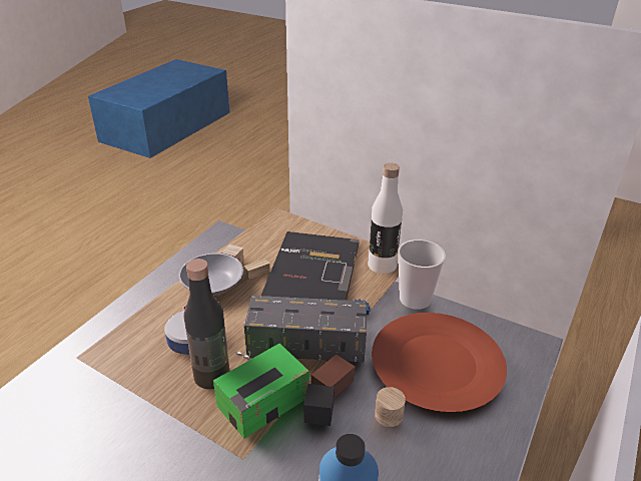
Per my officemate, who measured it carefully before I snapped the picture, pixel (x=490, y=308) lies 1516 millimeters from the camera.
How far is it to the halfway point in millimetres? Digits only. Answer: 758
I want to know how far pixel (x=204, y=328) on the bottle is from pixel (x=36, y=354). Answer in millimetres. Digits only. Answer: 1599
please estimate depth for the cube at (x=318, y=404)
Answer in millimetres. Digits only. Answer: 882
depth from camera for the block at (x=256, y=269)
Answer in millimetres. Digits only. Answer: 1185
